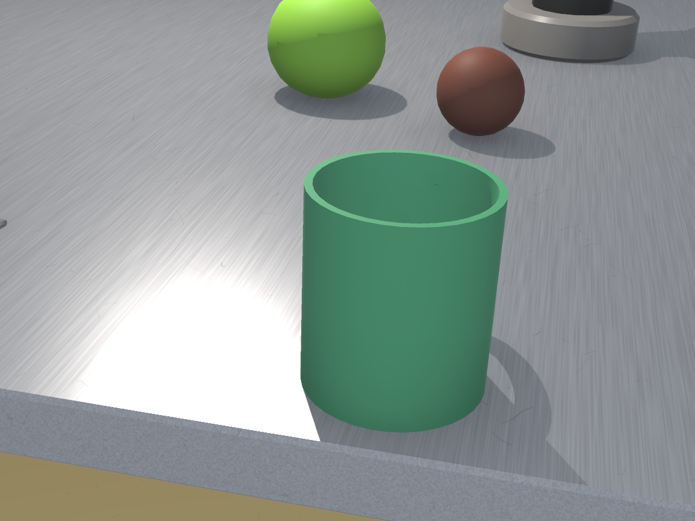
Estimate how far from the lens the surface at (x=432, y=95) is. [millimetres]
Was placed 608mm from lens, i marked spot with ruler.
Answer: 608
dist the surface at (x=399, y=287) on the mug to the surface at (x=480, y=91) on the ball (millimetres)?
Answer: 263
